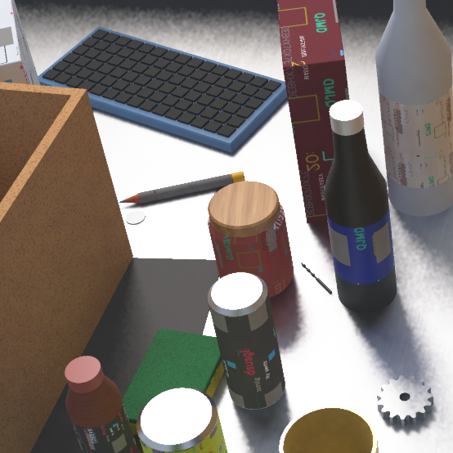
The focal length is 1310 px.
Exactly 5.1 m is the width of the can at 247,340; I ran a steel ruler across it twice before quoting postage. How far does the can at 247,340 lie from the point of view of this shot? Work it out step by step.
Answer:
5.1 m can't be right, so I'll go by the picture.
Actual size ≈ 5.1 cm
Endpoints: (219, 346), (276, 335)
Size in the image = √((276 - 219)² + (346 - 335)²) = 58 px
Distance = focal length · actual size / size in the image = 1310 · 5.1 / 58 = 115.2 cm
